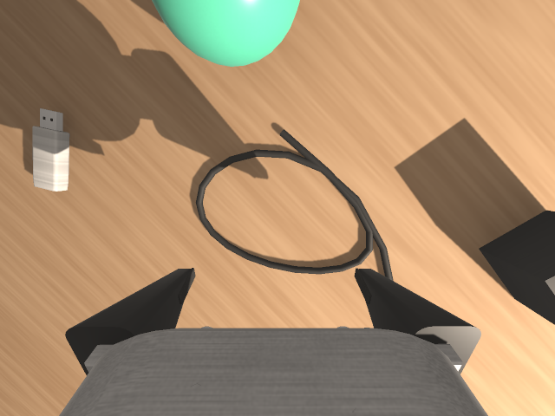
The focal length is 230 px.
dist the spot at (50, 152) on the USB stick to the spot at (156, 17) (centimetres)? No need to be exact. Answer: 11
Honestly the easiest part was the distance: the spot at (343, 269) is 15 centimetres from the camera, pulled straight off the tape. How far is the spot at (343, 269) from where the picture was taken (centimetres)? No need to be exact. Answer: 15
